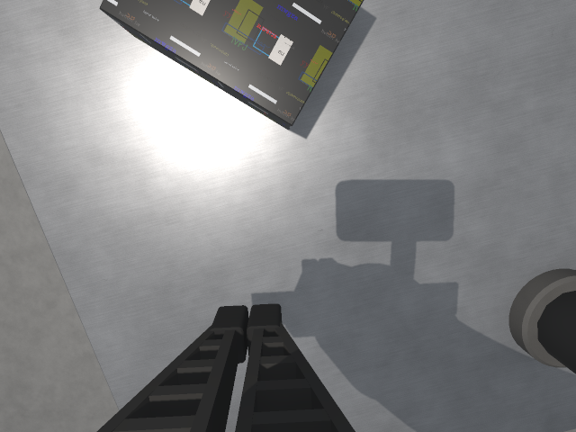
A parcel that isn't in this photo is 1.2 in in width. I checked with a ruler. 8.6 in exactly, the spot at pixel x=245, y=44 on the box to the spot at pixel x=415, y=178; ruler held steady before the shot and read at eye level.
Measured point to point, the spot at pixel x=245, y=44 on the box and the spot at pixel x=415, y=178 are 8.6 in apart.
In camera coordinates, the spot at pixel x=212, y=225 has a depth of 14.4 in.
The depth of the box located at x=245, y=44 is 10.5 in.
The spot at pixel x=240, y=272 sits 14.9 in from the camera.
